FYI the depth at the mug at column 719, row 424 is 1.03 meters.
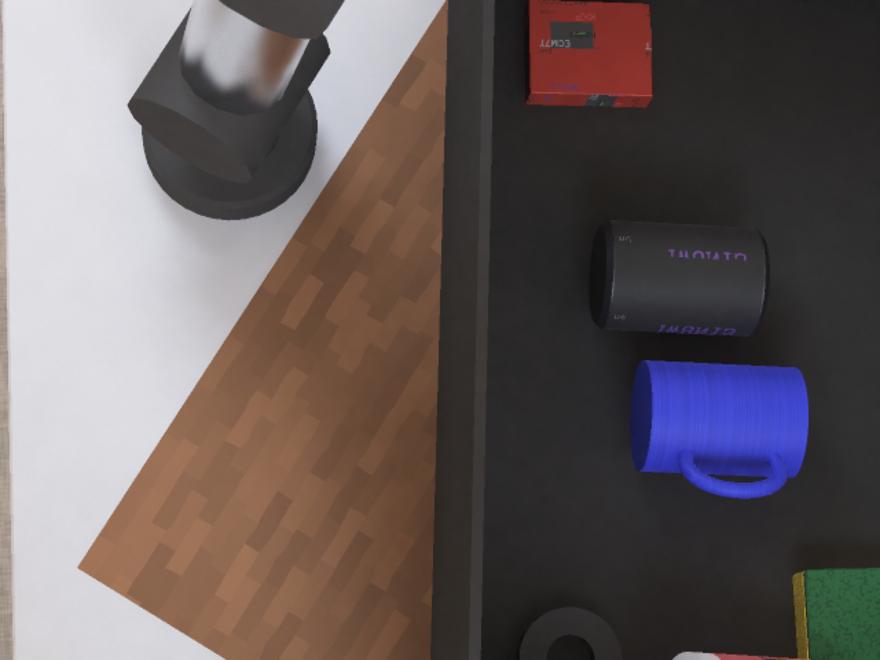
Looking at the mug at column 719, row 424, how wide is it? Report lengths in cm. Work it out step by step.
Depth = 103.0 cm, as given
Endpoints: (629, 425), (806, 434)
Span in the image = sqrt((806 - 629)**2 + (434 - 425)**2) = 177 px
Focal length ~ 1960 px
Real span = depth * span in the image / focal length = 103.0 * 177 / 1960 = 9.3 cm
